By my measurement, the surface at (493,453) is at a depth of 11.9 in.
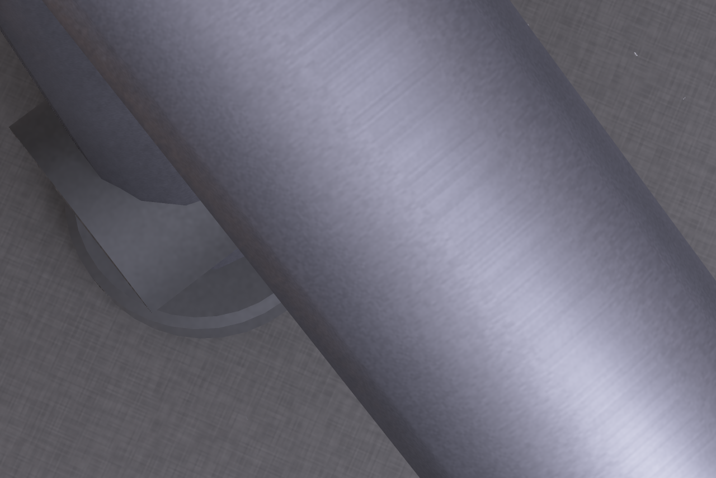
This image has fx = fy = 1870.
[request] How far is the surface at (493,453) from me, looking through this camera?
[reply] 11.9 in
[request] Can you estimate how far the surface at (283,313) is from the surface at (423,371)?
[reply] 17.7 in
